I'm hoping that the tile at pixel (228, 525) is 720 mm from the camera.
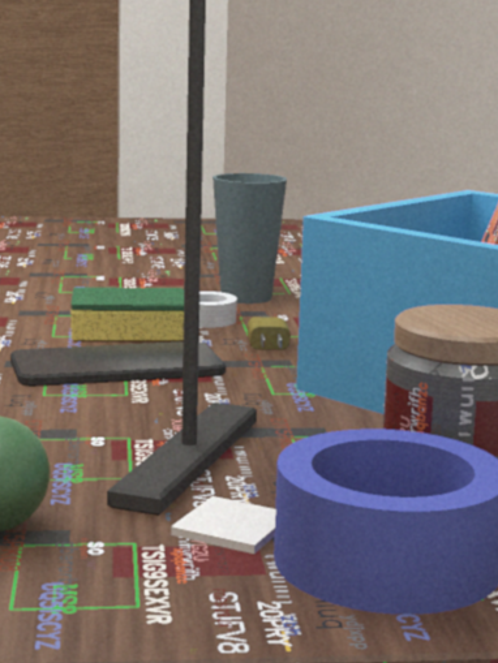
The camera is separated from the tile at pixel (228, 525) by 633 mm.
